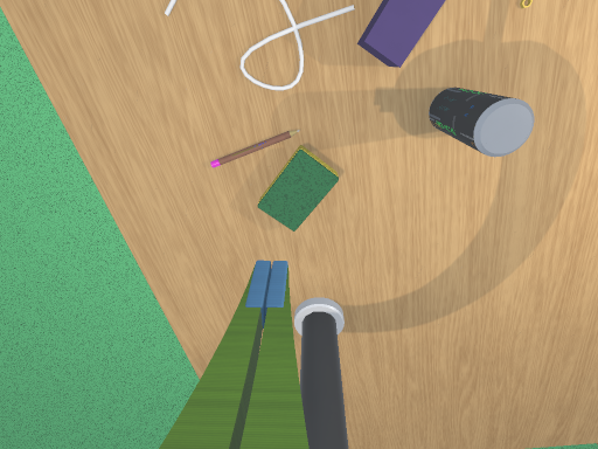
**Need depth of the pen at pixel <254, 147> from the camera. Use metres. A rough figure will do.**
~0.43 m.

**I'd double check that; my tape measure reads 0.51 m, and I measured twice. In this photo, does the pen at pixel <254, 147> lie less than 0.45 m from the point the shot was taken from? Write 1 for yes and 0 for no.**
0

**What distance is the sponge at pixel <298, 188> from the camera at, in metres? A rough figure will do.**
~0.52 m.

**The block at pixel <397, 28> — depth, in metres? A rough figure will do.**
~0.38 m.

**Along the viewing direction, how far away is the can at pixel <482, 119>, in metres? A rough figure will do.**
~0.34 m.

